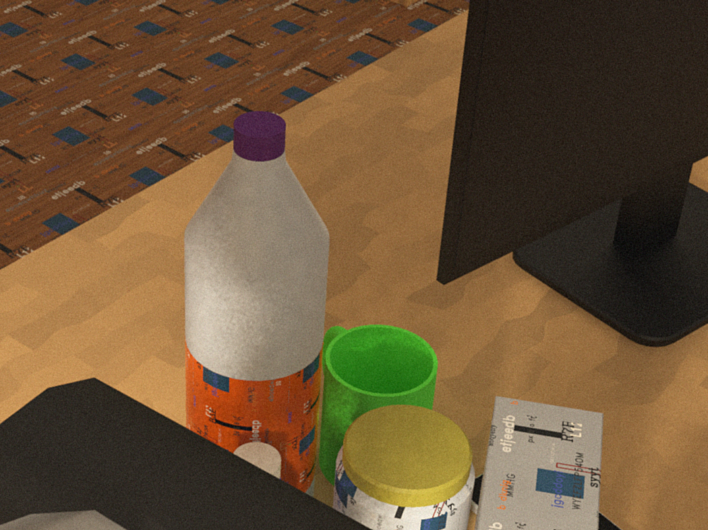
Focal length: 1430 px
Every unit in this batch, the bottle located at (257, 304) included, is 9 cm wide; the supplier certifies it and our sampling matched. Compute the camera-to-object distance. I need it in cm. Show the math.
Physical size ≈ 9.0 cm, as given
Edge pixels: (185, 297), (325, 306)
Apparent size = √((325 − 185)² + (306 − 297)²) = 140 px
Depth = focal length × physical size / apparent size = 1430 × 9.0 / 140 = 91.9 cm
